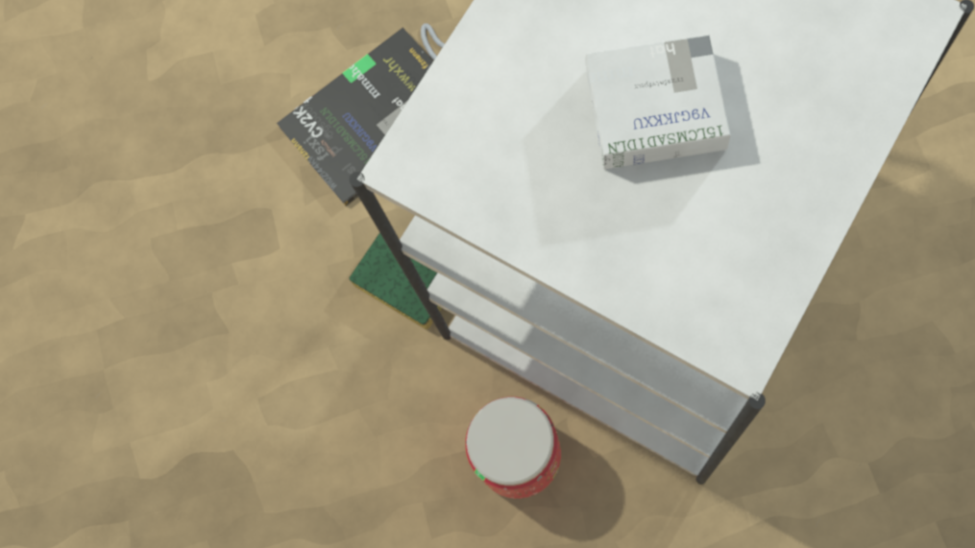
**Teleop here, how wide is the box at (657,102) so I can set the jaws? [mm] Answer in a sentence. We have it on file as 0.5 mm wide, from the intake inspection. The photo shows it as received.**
Roughly 85 mm. The 0.5 mm figure must have the wrong number or unit.

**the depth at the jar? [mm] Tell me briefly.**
About 1225 mm.

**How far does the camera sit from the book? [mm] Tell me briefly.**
1442 mm, roughly.

